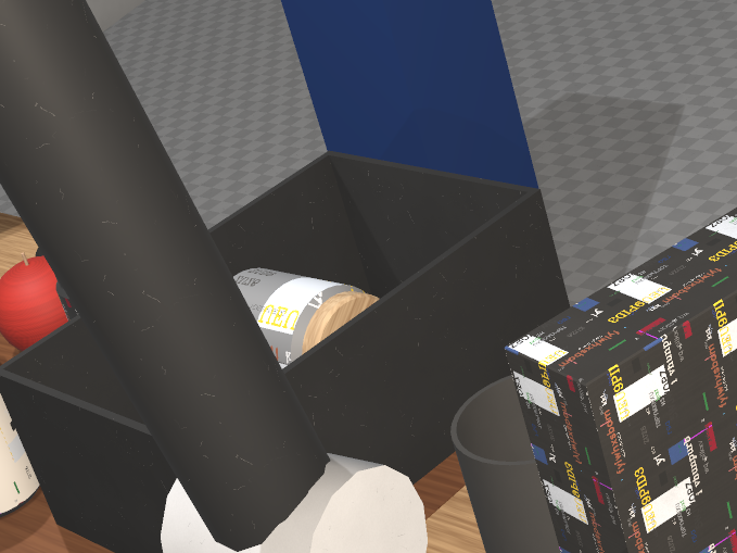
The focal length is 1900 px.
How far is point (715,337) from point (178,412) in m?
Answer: Approximately 0.253 meters.
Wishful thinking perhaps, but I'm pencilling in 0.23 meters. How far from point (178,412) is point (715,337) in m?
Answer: Estimated: 0.253 meters.
